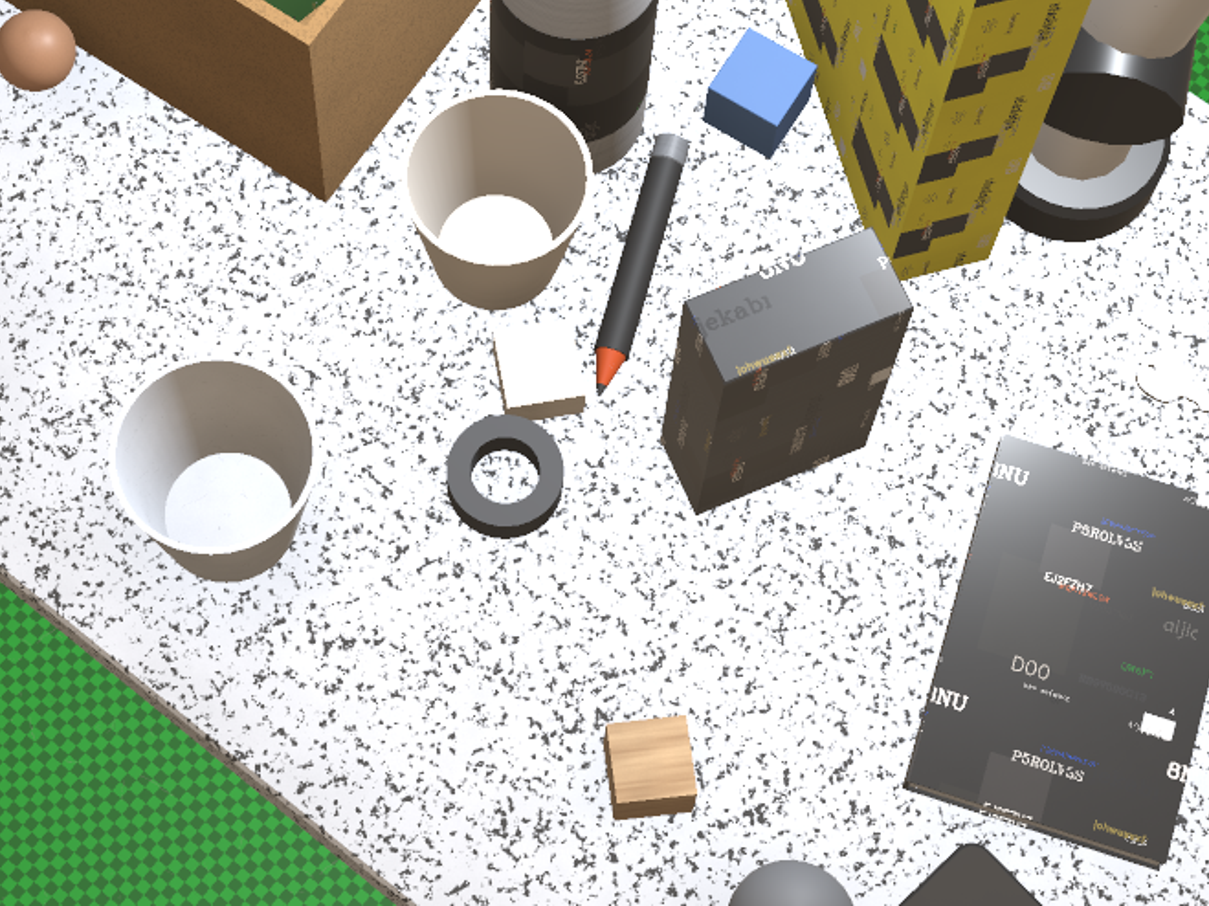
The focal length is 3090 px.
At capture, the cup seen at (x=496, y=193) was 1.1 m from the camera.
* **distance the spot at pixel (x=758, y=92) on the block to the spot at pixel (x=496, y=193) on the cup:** 0.1 m
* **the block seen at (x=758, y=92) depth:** 1.1 m
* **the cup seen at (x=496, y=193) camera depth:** 1.1 m
